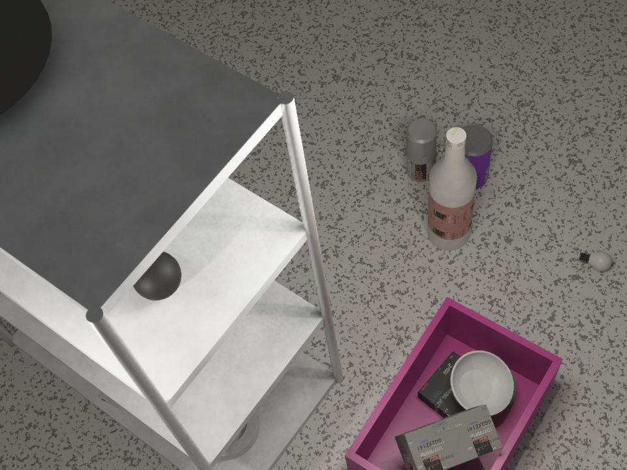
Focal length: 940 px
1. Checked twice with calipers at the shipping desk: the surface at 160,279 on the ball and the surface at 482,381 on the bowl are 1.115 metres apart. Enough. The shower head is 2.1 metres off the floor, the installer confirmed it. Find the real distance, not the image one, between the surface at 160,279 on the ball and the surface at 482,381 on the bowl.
1.115 metres.
